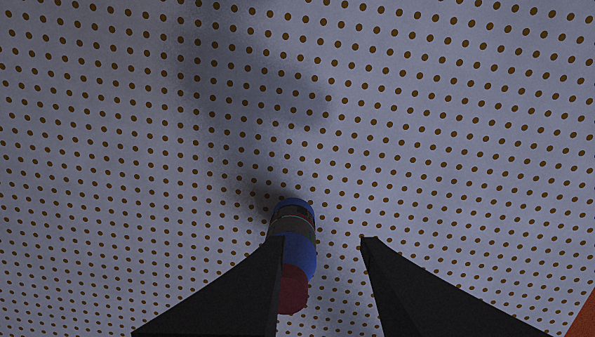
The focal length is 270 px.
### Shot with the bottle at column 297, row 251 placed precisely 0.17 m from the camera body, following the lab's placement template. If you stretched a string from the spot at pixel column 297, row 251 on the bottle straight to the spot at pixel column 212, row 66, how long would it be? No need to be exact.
Approximately 0.15 m

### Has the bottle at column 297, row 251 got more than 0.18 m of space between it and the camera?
No

